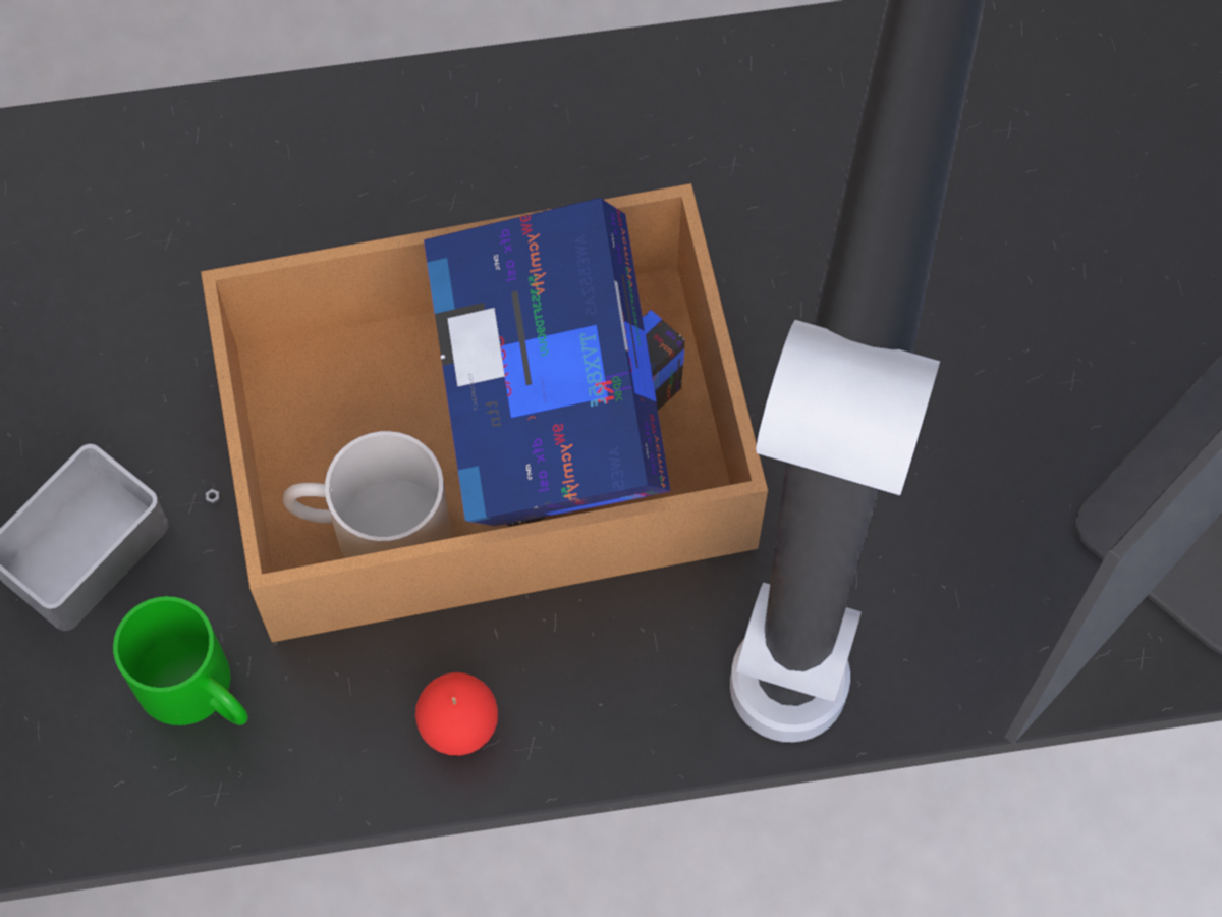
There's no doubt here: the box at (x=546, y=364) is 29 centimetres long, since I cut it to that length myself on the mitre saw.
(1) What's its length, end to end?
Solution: 29 centimetres
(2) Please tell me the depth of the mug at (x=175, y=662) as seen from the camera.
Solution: 242 centimetres
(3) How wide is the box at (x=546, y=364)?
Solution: 20 centimetres
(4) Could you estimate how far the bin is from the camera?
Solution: 247 centimetres
